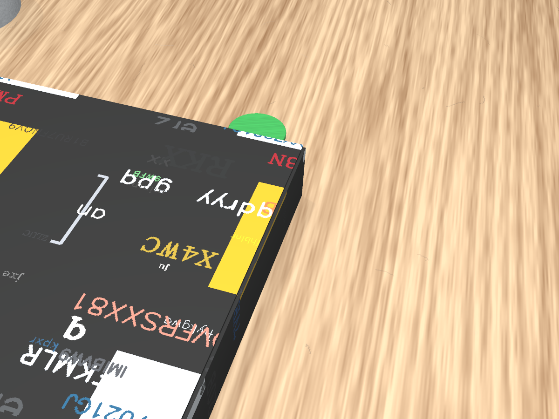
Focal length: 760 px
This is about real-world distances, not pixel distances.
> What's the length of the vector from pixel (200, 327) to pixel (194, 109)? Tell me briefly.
About 12.8 centimetres apart.
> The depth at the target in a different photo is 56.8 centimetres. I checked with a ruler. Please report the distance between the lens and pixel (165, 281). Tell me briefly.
21.1 centimetres from the camera.
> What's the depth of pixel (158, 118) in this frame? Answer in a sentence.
It's 26.3 centimetres away.
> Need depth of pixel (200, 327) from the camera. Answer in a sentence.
Its depth is about 20 centimetres.
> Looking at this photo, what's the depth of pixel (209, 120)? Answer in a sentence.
Pixel (209, 120) sits about 30.1 centimetres away.
